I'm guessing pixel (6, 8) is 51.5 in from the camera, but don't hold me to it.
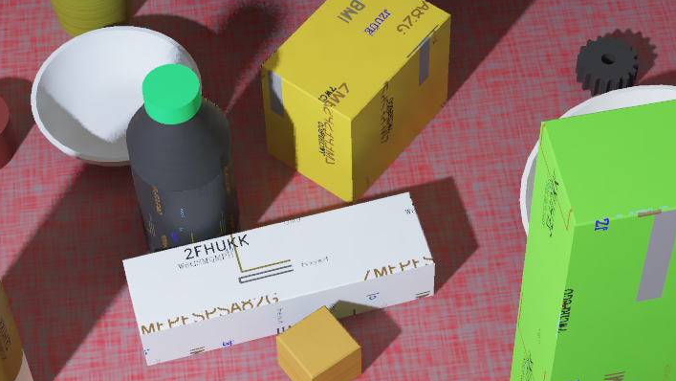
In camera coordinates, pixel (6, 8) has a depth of 45.9 in.
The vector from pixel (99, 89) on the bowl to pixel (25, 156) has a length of 2.5 in.
